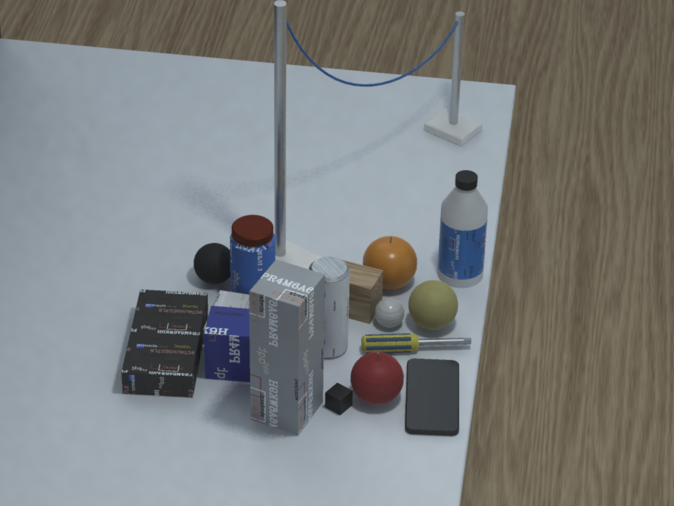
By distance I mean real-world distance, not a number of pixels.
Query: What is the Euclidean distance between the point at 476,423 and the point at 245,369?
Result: About 1.33 m
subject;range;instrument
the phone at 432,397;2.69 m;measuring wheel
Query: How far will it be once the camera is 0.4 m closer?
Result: 2.29 m
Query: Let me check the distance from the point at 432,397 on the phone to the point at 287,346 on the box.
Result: About 0.24 m
